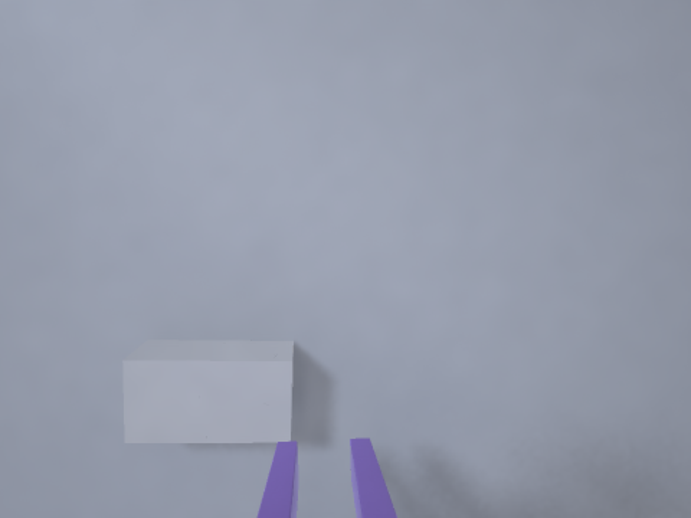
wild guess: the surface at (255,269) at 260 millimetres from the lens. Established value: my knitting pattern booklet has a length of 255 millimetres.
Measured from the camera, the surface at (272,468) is 126 millimetres away.
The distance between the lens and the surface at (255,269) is 192 millimetres.
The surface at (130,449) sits 194 millimetres from the camera.
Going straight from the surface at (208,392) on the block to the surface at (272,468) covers 55 millimetres.
